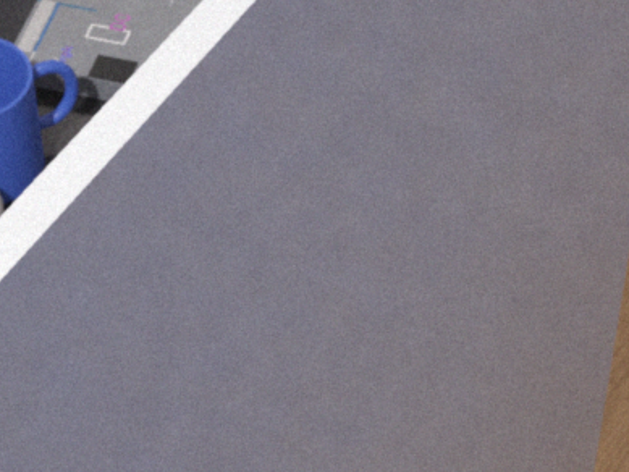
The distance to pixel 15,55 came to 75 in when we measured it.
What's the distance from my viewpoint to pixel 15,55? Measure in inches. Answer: 75 in.
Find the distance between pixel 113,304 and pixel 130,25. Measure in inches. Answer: 36 in.
